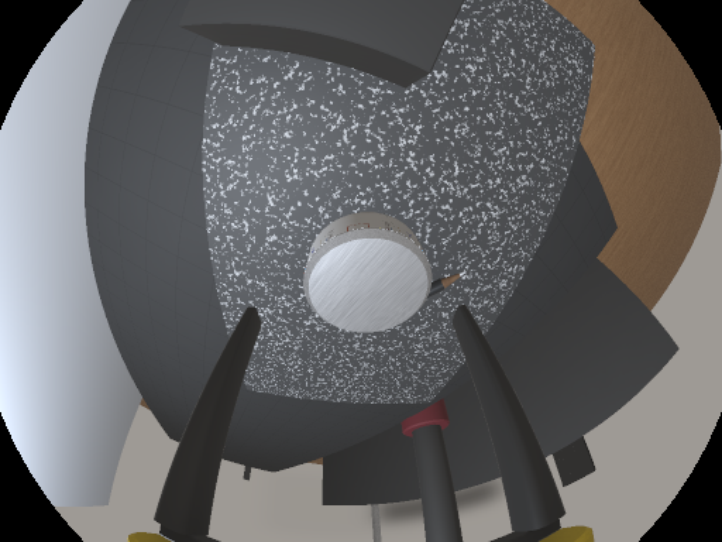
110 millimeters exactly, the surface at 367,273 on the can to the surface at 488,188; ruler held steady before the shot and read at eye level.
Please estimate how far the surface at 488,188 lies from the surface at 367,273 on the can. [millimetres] I get 110 millimeters.
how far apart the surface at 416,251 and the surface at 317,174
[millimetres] I get 80 millimeters.
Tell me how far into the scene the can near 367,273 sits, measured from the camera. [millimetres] Depth: 148 millimeters.
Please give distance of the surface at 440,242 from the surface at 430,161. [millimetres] It comes to 63 millimeters.
